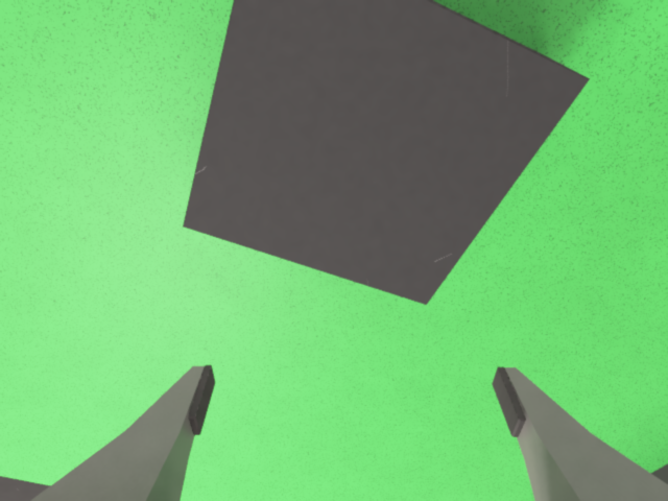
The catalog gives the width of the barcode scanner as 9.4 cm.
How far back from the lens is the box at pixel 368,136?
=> ~27.3 cm
